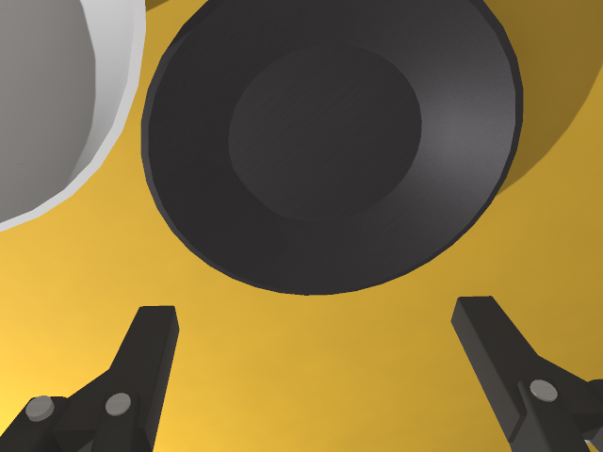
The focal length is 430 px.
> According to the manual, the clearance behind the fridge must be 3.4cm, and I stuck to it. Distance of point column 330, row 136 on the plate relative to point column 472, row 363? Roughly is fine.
12cm
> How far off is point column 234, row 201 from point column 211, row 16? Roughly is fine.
9cm
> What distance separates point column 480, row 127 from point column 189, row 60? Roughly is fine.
12cm
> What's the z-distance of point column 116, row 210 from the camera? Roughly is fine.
22cm
